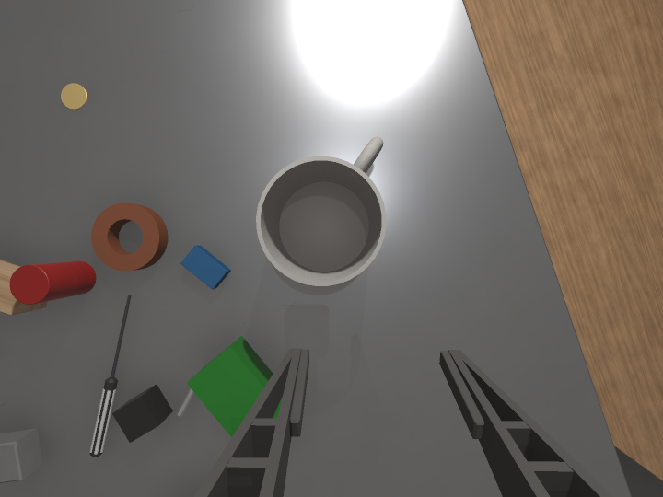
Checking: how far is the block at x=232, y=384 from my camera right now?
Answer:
approximately 33.6 cm
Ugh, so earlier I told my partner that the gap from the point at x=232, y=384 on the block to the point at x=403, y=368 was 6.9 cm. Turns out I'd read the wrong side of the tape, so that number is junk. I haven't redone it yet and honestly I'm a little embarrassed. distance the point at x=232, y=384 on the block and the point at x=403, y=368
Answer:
approximately 15.8 cm
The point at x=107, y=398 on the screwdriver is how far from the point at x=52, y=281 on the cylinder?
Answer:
approximately 12.4 cm
